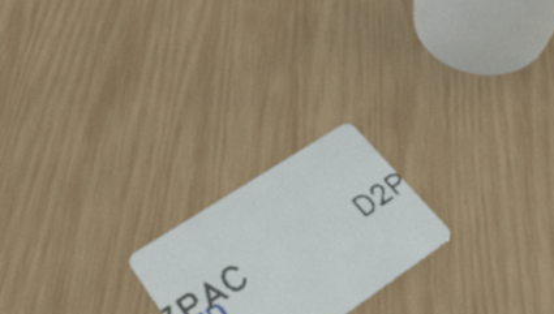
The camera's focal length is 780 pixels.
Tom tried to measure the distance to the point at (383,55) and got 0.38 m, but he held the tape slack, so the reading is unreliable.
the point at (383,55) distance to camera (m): 0.28
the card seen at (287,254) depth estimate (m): 0.24
